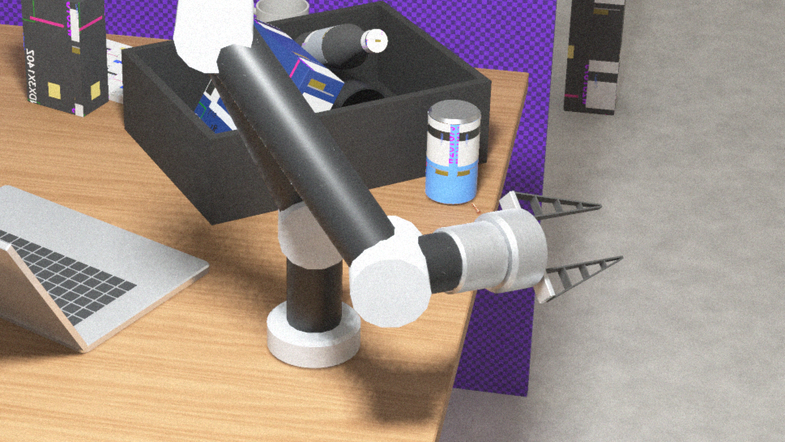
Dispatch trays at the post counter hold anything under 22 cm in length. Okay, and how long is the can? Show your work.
Depth ≈ 243.4 cm
Edges: (449, 204), (455, 100)
Apparent size = √((455 − 449)² + (204 − 100)²) = 104 px
Focal length ≈ 1920 px
Physical size = depth × apparent size ÷ focal length = 243.4 × 104 ÷ 1920 = 13.2 cm
